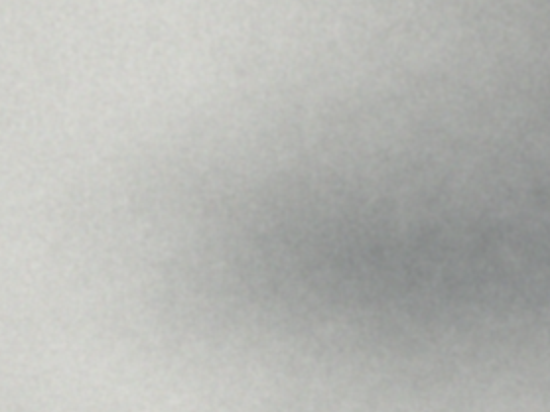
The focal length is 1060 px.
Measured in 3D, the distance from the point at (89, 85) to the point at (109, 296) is 1.7 inches.
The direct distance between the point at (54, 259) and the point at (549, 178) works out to 3.8 inches.
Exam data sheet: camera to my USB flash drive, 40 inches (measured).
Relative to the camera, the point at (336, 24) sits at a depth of 7.3 inches.
